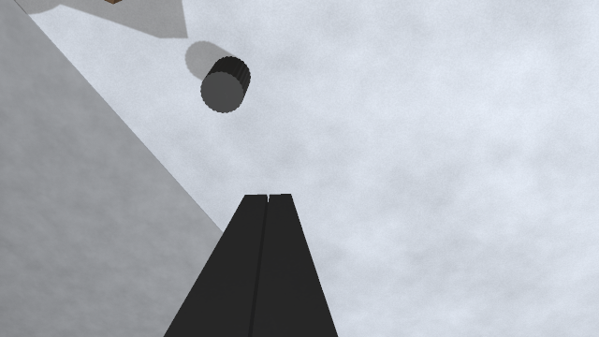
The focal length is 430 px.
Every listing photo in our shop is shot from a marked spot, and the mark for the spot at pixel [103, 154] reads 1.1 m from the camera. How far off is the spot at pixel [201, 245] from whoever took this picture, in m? 1.24 m
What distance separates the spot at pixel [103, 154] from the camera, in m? 1.1 m
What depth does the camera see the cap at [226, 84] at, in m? 0.21 m
